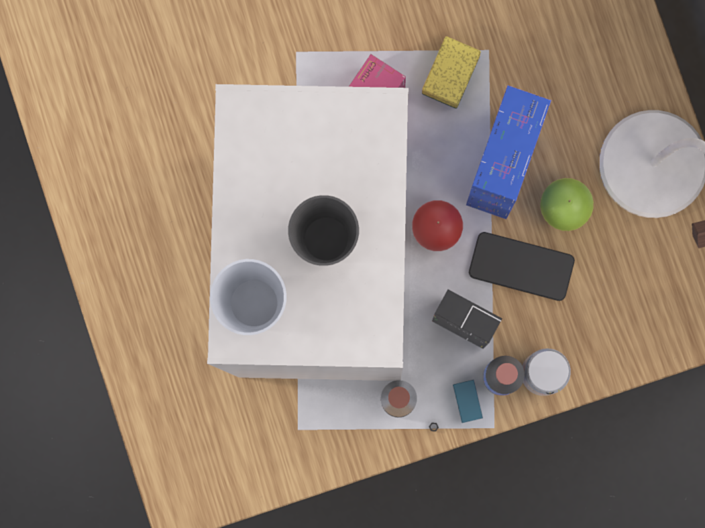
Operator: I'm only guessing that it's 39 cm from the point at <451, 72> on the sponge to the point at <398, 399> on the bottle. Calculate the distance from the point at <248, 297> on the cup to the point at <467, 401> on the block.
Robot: 56 cm
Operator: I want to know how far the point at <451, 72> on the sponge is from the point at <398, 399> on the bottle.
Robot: 51 cm
